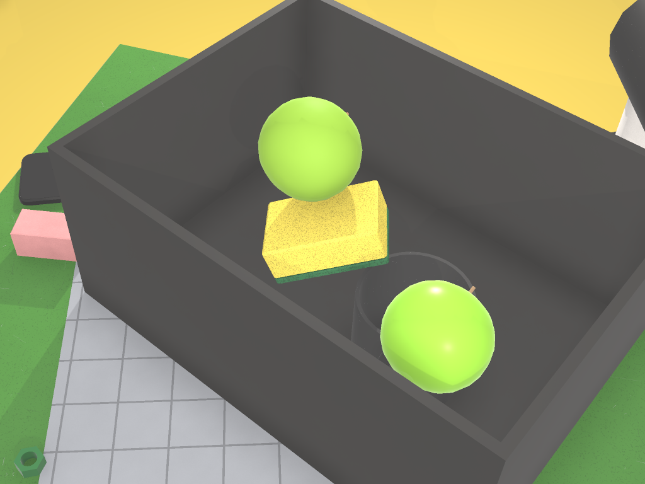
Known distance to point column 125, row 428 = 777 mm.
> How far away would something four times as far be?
3108 mm
